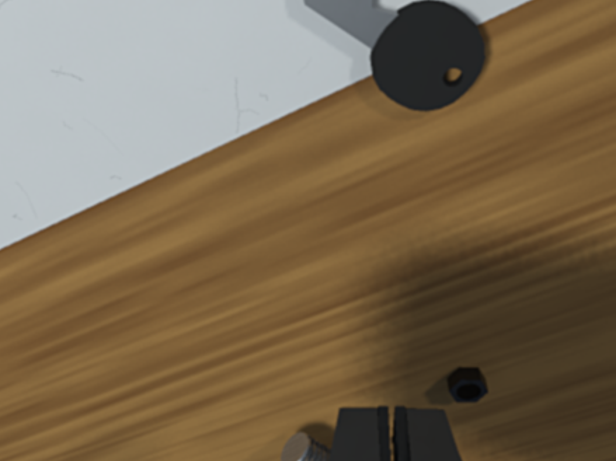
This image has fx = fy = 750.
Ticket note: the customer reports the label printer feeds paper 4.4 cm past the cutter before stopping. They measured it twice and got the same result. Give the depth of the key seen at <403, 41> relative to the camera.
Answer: 14.6 cm.
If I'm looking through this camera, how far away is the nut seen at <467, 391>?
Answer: 20.9 cm.
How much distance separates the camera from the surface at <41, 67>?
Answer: 15.5 cm.
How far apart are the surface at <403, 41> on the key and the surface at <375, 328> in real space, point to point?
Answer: 8.2 cm.
